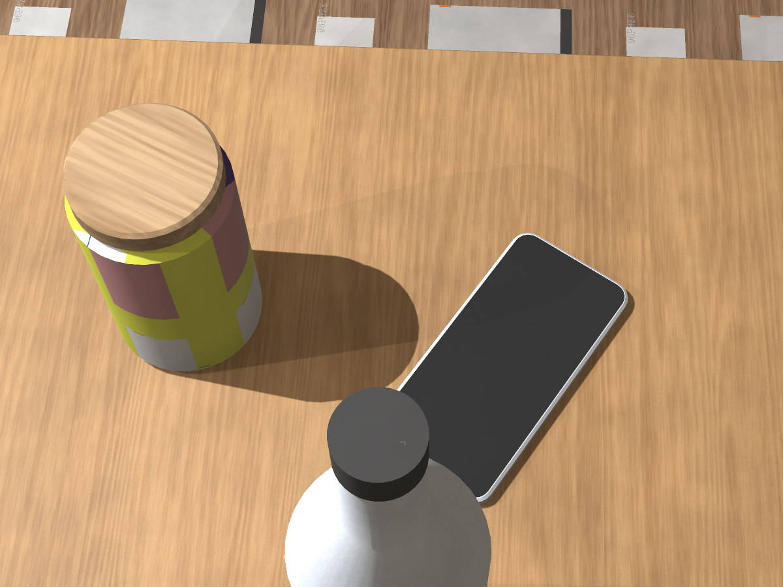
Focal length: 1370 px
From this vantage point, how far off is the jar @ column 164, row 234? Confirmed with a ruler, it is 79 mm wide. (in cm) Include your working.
True size = 7.9 cm (given)
Edges: (92, 270), (240, 202)
Size in the image = sqrt((240 - 92)**2 + (270 - 202)**2) = 163 px
Depth = focal length * true size / size in the image = 1370 * 7.9 / 163 = 66.4 cm
